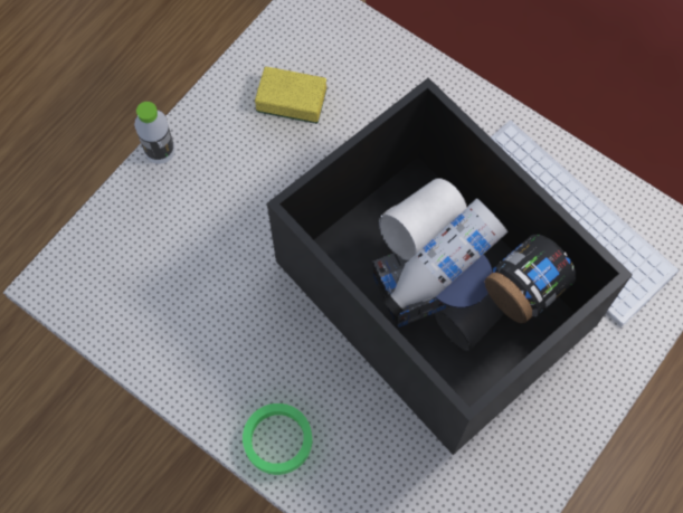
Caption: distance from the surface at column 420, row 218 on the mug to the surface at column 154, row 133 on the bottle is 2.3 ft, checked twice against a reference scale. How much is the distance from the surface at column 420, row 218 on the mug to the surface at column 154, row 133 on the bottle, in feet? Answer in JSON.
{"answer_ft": 2.3}
